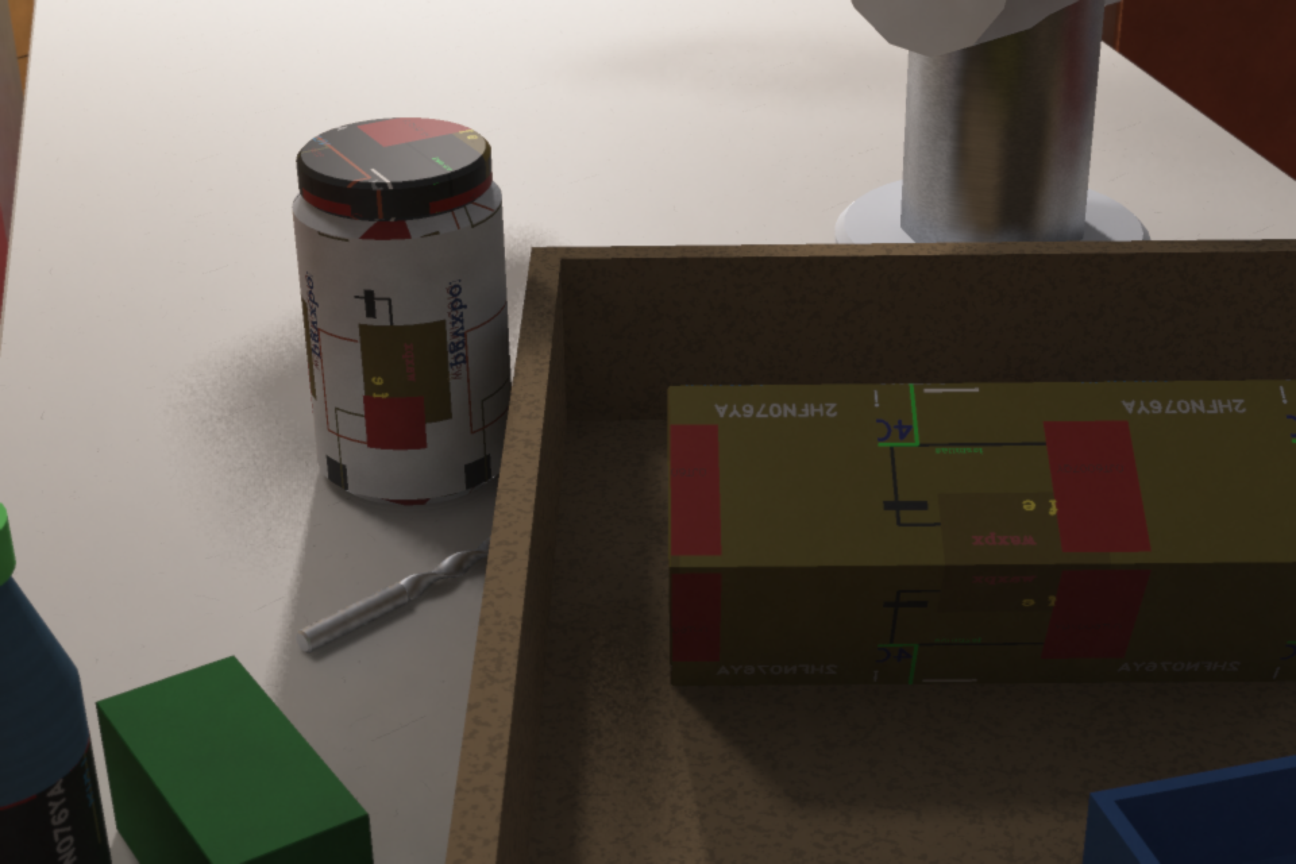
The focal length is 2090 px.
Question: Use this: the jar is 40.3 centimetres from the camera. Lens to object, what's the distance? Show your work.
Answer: Distance ≈ 40.3 cm (given)
There's nothing to calculate: the depth is 40.3 cm.
